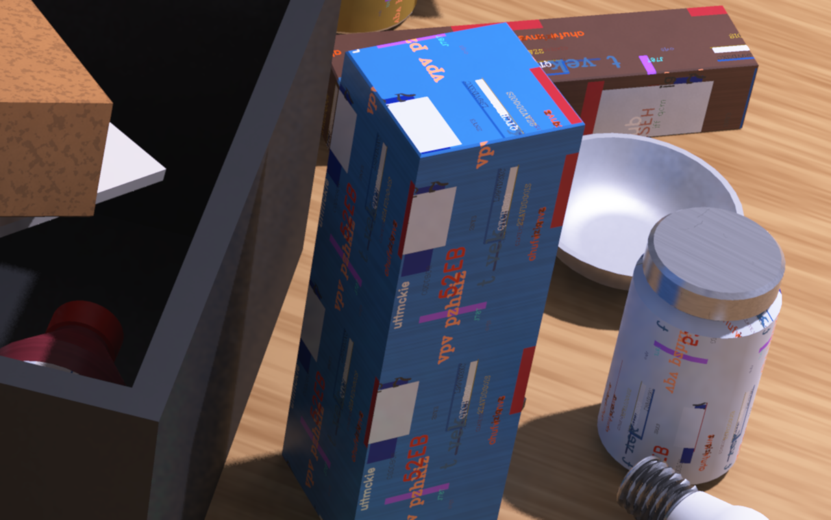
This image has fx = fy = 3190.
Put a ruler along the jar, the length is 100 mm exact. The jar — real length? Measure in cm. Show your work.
Physical size ≈ 10.0 cm (as stated)
No estimate is needed, so the answer is 10.0 cm.
